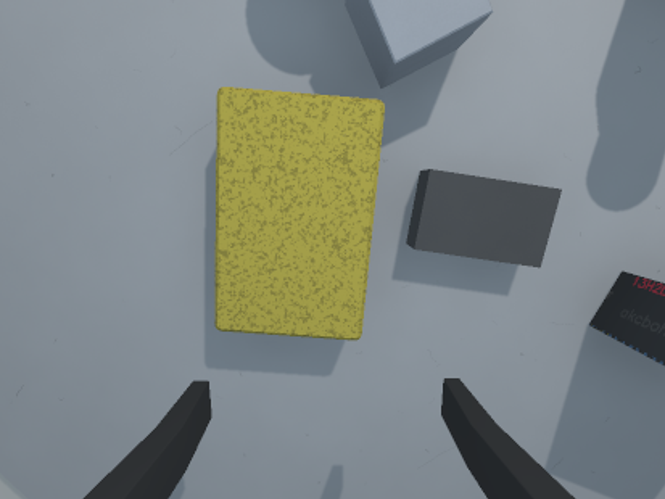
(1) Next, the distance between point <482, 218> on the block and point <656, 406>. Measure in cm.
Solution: 17.5 centimetres.
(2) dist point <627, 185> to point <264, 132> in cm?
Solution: 19.4 centimetres.
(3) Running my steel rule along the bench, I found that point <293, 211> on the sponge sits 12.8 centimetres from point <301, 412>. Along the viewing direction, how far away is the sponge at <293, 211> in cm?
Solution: 16.6 centimetres.
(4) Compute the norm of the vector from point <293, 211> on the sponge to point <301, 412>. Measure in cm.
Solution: 12.8 centimetres.
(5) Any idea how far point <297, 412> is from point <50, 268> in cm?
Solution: 16.1 centimetres.
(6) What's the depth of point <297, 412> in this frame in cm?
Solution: 22.1 centimetres.
